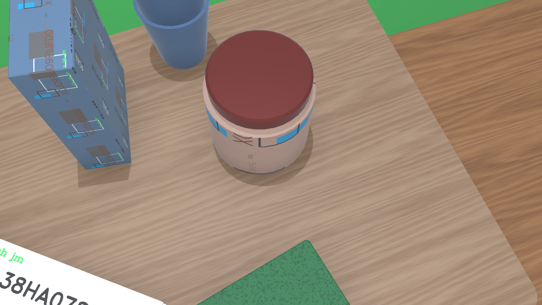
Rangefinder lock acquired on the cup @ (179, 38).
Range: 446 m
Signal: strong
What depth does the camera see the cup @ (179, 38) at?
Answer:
About 446 millimetres, going by the photo. Is 446 m a typo?
